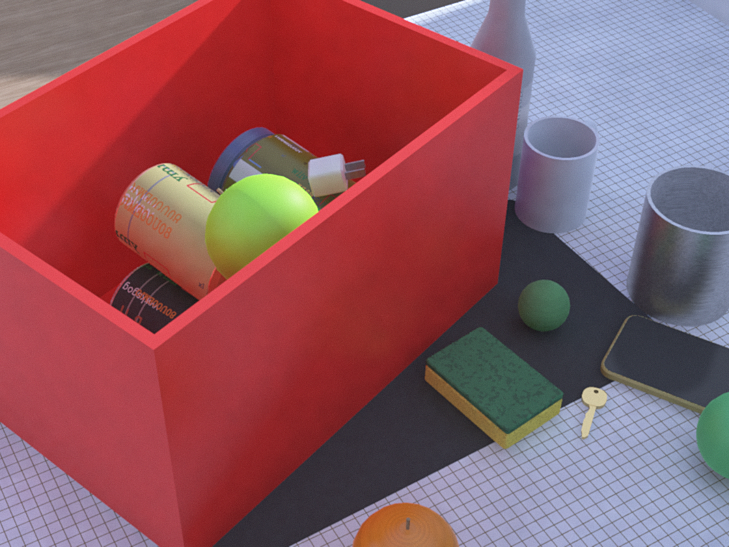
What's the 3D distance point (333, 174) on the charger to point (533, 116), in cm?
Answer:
Approx. 39.9 centimeters.
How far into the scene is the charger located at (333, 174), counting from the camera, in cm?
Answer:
Approx. 89.6 centimeters.
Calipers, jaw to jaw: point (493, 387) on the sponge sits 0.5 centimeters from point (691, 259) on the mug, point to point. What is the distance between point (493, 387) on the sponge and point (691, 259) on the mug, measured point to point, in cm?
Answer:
0.5 centimeters can't be right. It looks like about 19.4 centimeters.
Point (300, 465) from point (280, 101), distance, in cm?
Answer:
Approx. 36.3 centimeters.
